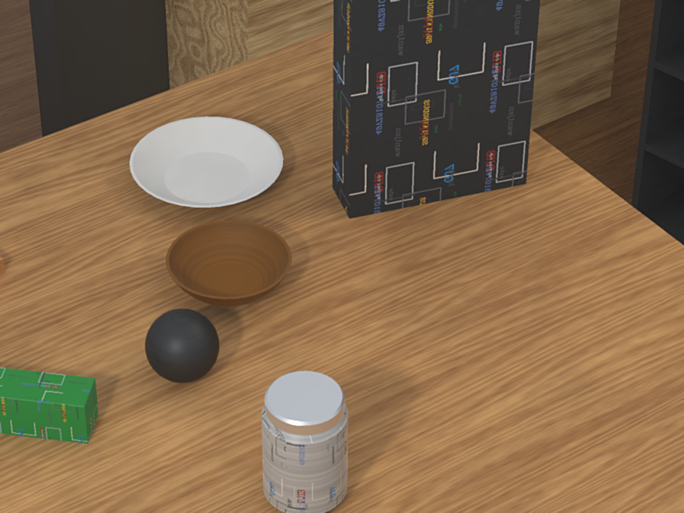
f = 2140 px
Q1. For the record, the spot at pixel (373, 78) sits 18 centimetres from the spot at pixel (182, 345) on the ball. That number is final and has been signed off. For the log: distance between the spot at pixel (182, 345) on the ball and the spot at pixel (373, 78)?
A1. 18 centimetres

